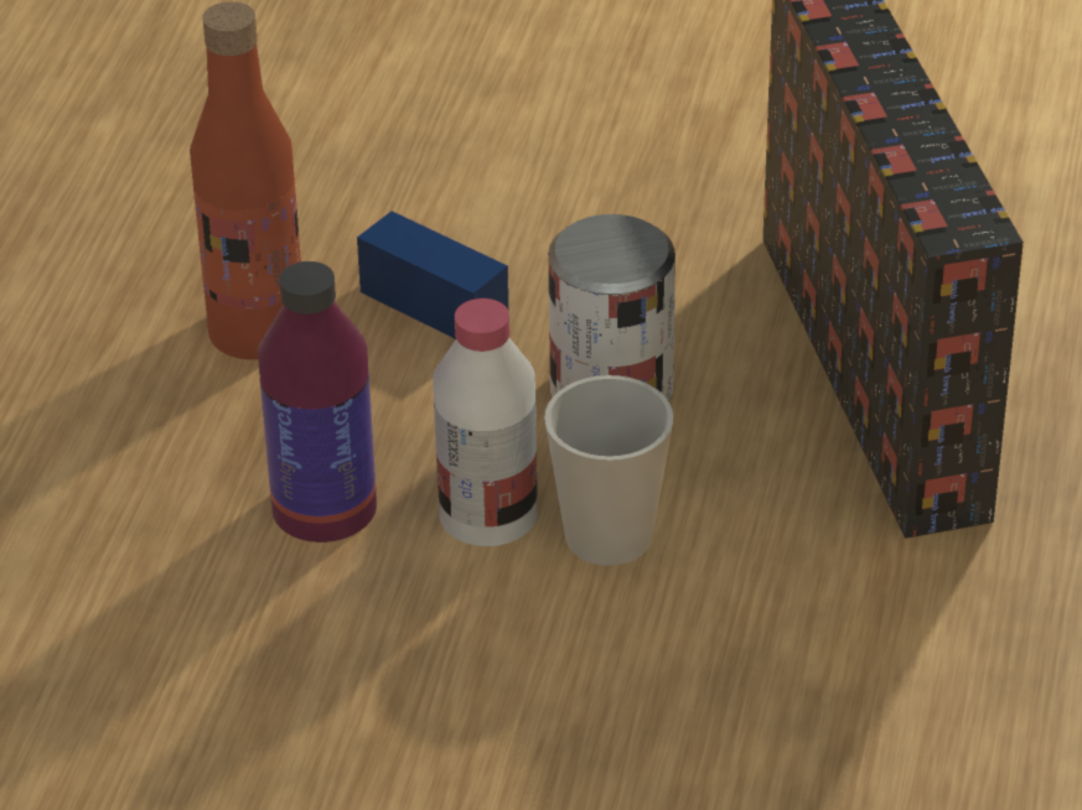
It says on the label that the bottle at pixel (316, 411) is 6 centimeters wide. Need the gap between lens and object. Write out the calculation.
Actual size = 6.0 cm (from the question)
Endpoints: (261, 405), (370, 397)
Size in pixels = sqrt((370 - 261)**2 + (405 - 397)**2) = 109 px
Focal length ~ 3240 px
Depth = focal length * actual size / size in pixels = 3240 * 6.0 / 109 = 178.3 cm
